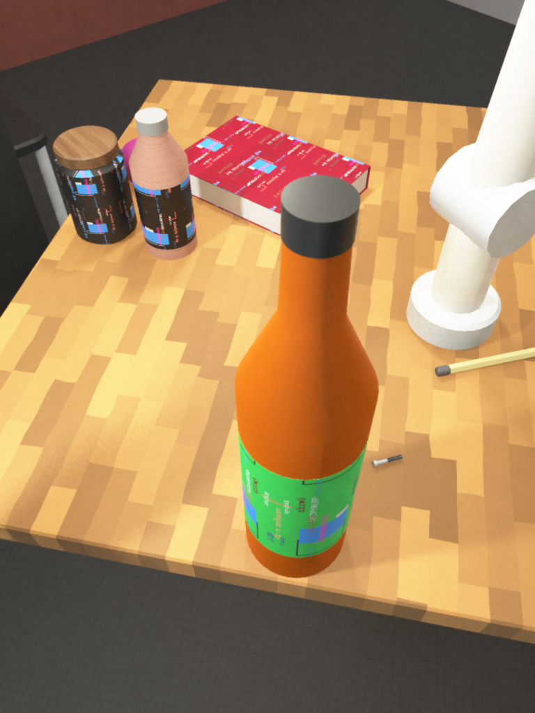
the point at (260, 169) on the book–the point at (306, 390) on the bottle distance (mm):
502
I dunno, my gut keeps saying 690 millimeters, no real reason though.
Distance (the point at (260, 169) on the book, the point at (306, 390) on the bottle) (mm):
502
